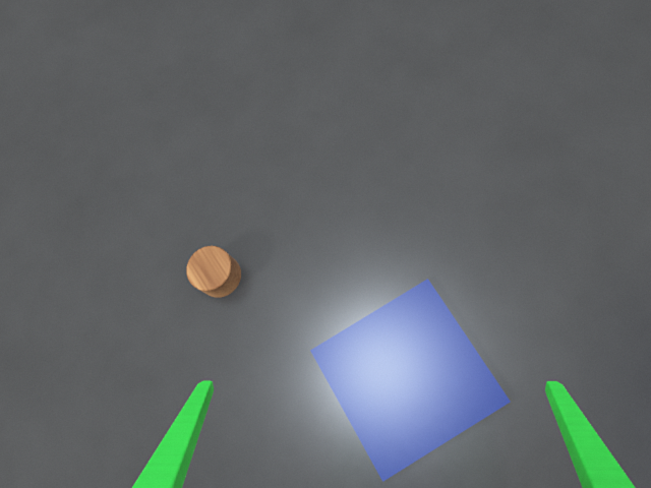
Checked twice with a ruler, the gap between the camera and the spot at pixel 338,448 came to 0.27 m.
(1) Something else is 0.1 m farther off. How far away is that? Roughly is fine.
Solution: It works out to 0.37 m.
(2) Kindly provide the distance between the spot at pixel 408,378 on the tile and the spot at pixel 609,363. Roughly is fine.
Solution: It comes to 0.1 m.
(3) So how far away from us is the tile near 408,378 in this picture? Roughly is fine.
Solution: 0.27 m.
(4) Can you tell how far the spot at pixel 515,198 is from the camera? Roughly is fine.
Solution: That's 0.29 m.
